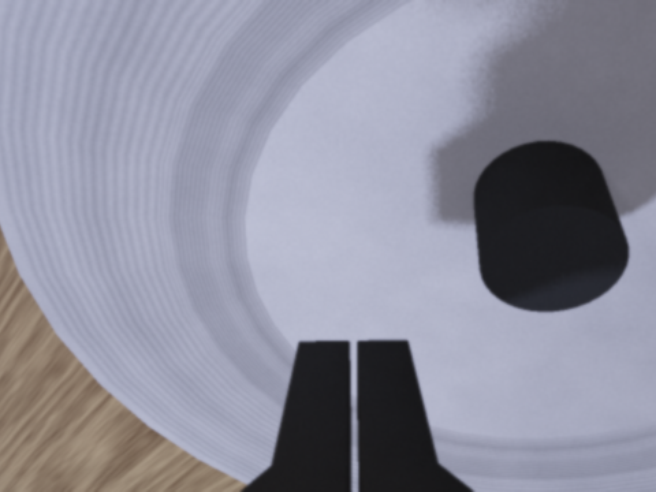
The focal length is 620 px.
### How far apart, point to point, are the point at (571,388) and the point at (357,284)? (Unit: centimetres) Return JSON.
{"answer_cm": 7}

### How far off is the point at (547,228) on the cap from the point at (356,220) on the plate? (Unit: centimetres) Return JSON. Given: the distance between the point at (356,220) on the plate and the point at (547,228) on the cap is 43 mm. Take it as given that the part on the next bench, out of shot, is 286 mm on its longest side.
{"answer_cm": 4.3}

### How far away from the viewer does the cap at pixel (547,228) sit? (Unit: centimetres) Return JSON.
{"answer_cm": 10.3}

